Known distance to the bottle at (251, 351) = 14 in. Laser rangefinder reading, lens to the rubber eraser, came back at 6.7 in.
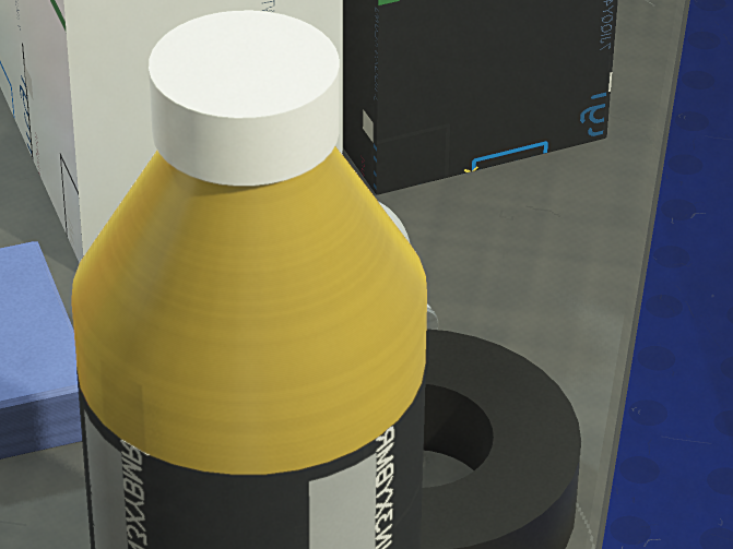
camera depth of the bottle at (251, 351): 14 in
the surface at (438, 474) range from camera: 18.8 in
